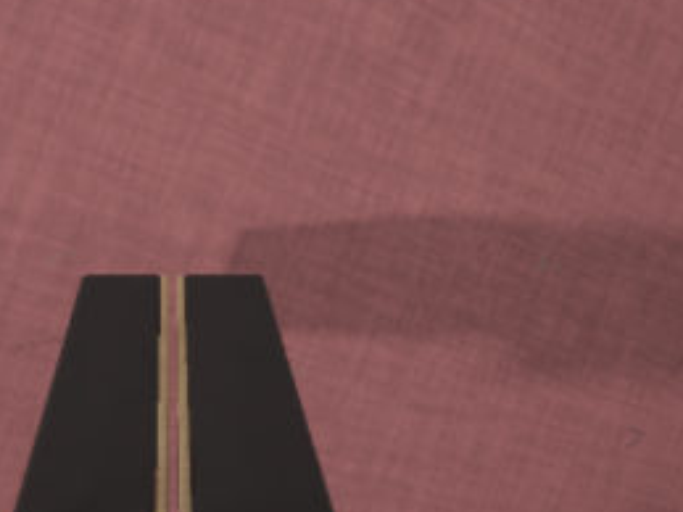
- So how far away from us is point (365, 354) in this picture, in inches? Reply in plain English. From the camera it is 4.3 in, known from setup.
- The stated value is 4.3 in.
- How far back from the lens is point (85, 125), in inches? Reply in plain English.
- Depth: 3.4 in.
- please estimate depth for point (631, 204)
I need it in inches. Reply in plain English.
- The depth is 4.9 in.
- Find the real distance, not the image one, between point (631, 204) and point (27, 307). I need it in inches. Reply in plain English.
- 3.3 in
